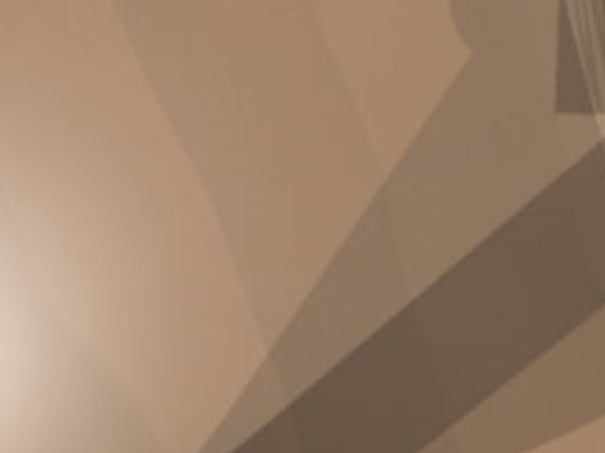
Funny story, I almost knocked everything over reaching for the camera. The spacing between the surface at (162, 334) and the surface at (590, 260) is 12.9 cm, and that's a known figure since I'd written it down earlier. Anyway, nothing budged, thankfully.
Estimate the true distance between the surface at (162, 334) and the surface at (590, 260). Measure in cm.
12.9 cm.
